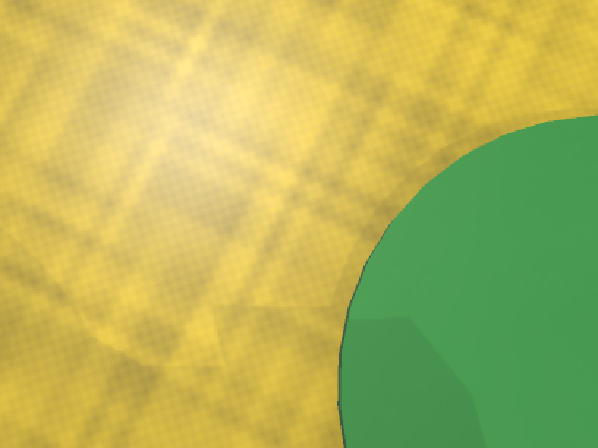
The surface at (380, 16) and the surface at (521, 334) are 2.4 in apart.
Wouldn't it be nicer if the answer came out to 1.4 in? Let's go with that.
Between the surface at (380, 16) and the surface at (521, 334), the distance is 2.4 in.
